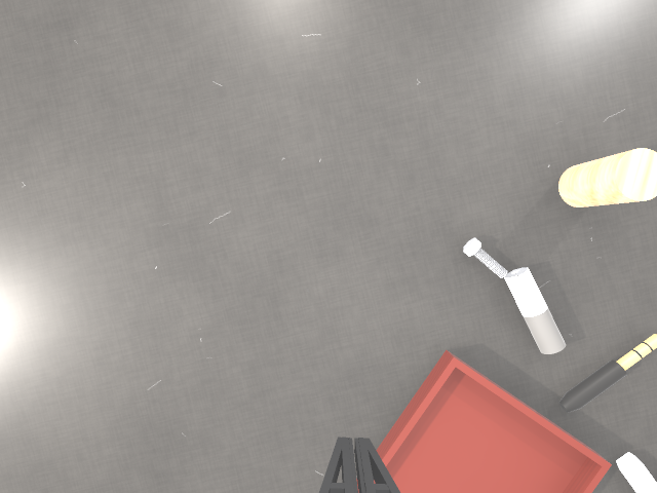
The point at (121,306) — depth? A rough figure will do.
Roughly 10 inches
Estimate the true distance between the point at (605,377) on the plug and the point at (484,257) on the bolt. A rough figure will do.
Roughly 4 inches
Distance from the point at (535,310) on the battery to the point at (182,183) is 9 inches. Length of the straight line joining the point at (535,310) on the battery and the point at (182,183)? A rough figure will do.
9 inches
